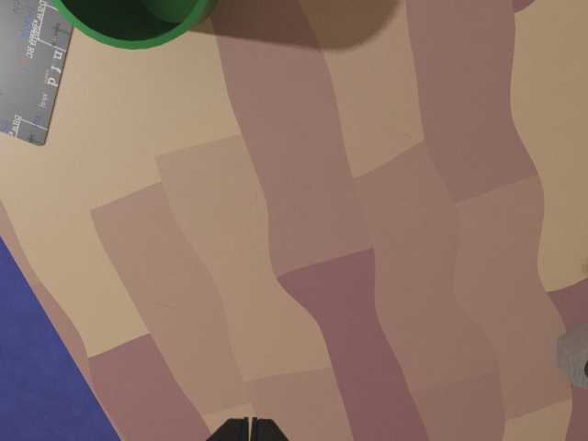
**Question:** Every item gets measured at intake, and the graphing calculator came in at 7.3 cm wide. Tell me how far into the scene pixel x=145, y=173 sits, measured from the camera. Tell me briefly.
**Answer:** The distance from the camera to pixel x=145, y=173 is 27.6 cm.

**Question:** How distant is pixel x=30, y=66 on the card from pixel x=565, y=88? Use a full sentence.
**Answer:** In the real scene, pixel x=30, y=66 on the card and pixel x=565, y=88 are separated by 29.4 cm, point to point.

